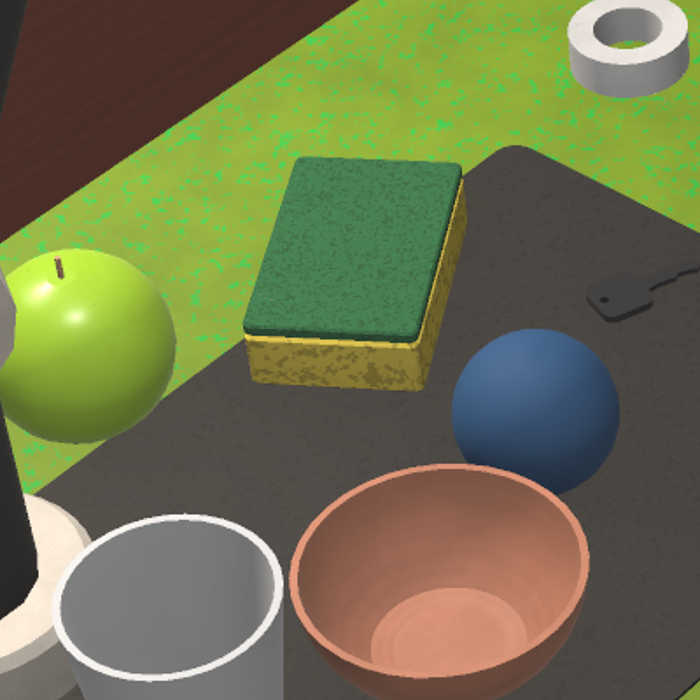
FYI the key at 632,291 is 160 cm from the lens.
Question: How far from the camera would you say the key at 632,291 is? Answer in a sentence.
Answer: The camera sees the key at 632,291 at a depth of 160 cm.

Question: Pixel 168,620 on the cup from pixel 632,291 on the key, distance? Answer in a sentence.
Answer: The distance from pixel 168,620 on the cup to pixel 632,291 on the key is 33 cm.

